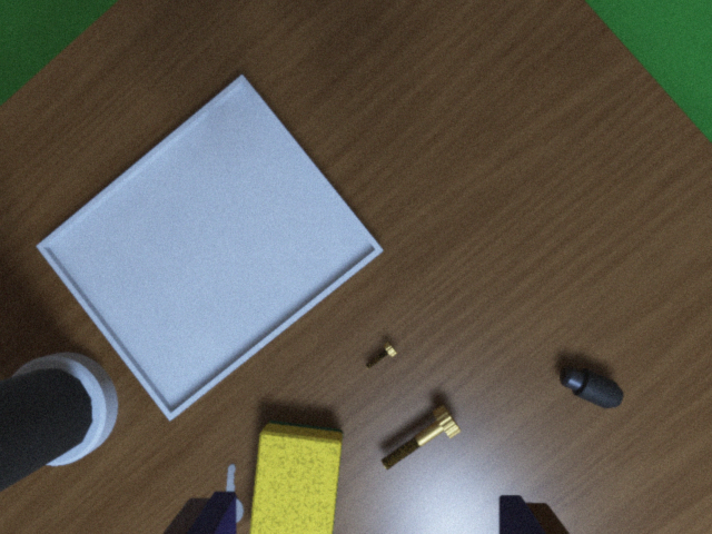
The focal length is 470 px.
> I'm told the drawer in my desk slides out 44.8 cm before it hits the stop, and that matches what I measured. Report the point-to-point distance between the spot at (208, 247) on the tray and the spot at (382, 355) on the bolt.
~17 cm.
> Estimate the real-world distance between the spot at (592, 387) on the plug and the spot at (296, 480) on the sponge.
~23.6 cm.
